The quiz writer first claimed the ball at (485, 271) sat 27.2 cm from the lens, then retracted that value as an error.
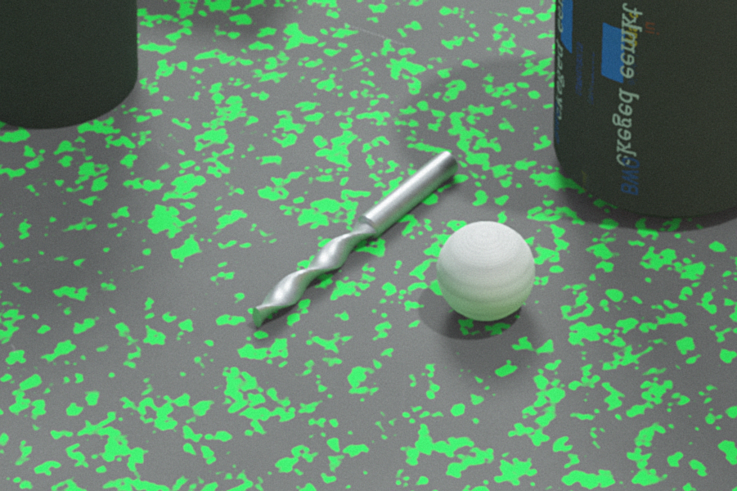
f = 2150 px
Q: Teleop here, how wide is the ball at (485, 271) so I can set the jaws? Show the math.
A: Depth ~ 54.9 cm
Edges: (437, 271), (534, 271)
Apparent size = 534 - 437 = 97 px
True size = depth * apparent size / focal length = 54.9 * 97 / 2150 = 2.5 cm
